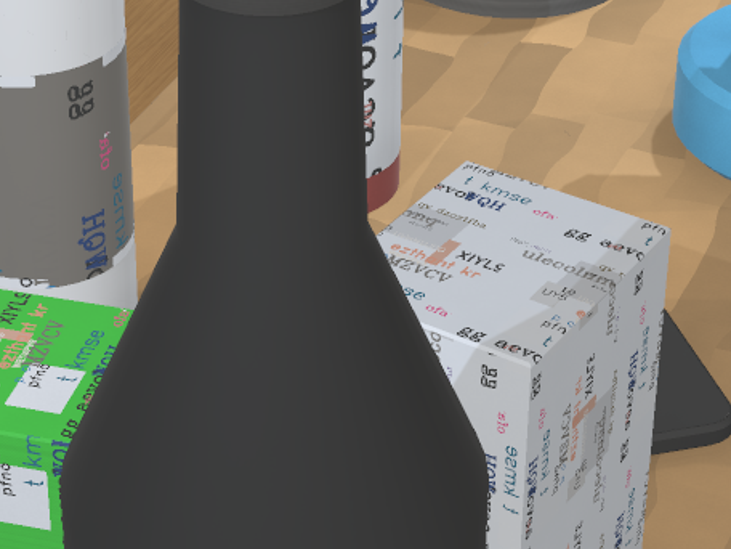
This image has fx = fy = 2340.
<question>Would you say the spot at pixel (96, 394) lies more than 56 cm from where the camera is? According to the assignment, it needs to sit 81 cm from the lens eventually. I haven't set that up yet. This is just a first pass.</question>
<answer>no</answer>
